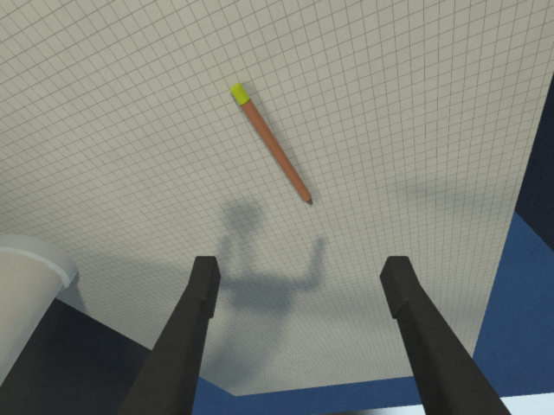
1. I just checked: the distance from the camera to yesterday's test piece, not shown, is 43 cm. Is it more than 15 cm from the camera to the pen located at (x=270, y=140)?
Yes
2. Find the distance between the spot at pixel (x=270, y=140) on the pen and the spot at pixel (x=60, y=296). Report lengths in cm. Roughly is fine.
38 cm
